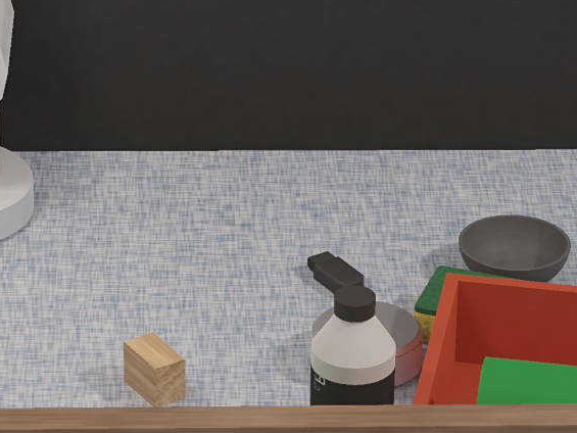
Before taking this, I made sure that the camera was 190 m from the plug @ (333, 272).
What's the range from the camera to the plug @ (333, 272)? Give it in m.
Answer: 190 m can't be right. It looks like about 2.82 m.
